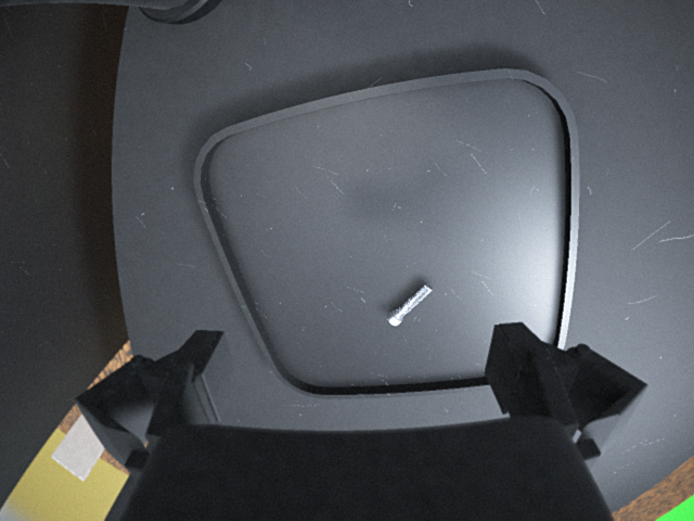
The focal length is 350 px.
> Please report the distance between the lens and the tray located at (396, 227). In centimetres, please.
26.4 centimeters
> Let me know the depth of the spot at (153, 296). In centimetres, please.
35.7 centimeters
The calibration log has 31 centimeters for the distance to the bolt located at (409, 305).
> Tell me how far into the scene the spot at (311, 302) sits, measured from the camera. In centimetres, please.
34.1 centimeters
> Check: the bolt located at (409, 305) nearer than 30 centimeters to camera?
no
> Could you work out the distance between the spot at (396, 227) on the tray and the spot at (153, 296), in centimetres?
30.9 centimeters
